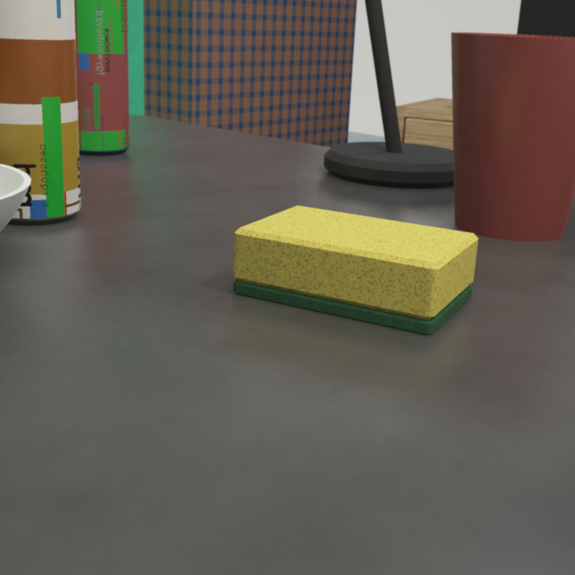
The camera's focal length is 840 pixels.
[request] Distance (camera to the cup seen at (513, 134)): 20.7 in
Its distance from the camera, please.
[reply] 20.7 in
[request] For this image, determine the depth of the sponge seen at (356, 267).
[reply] 15.3 in
